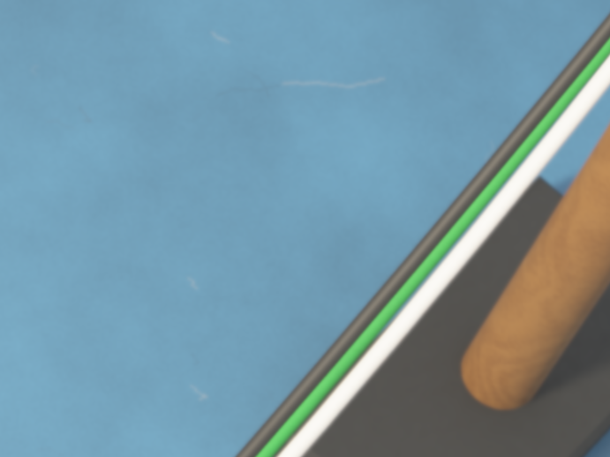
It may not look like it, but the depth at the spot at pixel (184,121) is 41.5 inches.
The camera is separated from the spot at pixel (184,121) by 41.5 inches.
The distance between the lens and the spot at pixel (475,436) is 39.9 inches.
